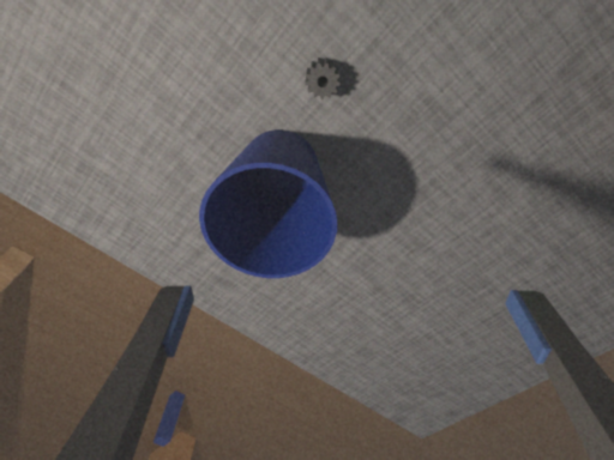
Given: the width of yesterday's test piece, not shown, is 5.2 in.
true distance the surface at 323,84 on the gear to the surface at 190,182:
5.4 in
